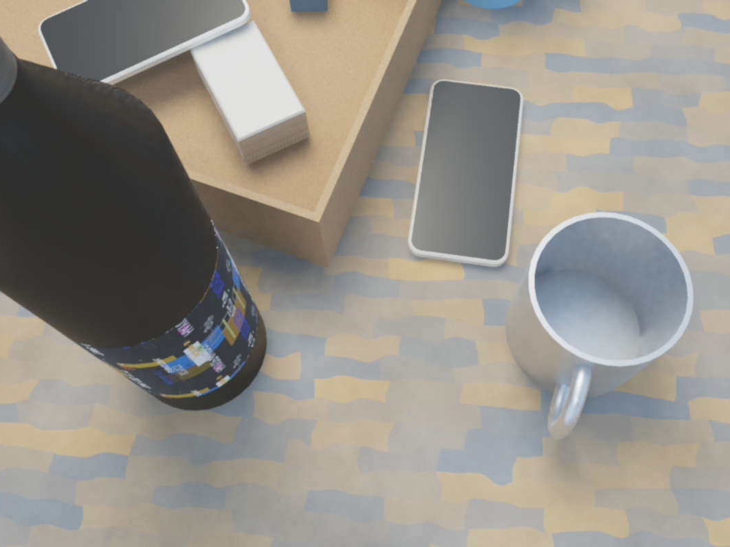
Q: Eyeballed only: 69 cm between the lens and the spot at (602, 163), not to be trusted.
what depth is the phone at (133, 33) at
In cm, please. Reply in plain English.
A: The camera is separated from the phone at (133, 33) by 53.1 cm.
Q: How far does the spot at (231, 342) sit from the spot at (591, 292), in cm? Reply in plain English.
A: In the real scene, the spot at (591, 292) and the spot at (231, 342) are separated by 24.2 cm, point to point.
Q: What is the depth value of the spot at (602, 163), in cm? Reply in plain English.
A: The depth of the spot at (602, 163) is 53.6 cm.
